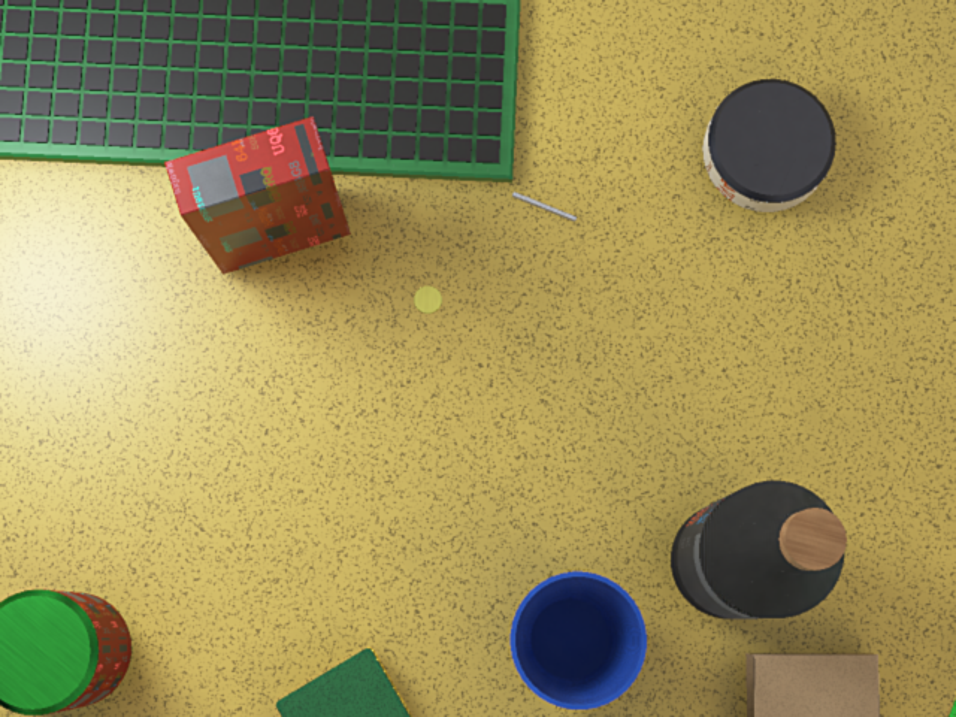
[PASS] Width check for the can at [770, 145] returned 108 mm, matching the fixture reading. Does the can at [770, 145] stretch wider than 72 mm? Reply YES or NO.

YES

